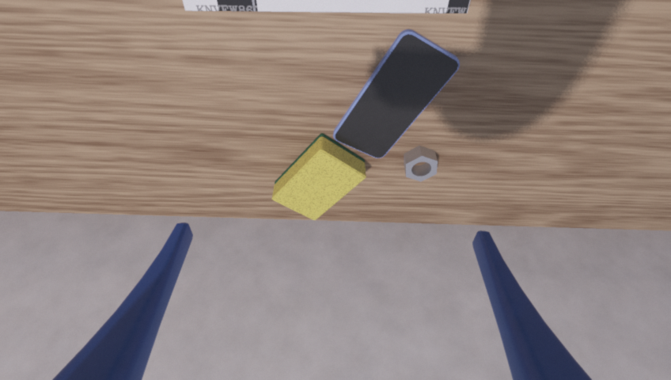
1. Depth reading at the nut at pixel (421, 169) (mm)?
486 millimetres
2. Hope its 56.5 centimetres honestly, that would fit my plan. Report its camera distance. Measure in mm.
486 millimetres
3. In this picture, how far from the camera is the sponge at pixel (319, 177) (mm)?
462 millimetres
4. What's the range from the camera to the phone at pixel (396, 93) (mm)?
406 millimetres
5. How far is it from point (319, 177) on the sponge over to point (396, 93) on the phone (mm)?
136 millimetres
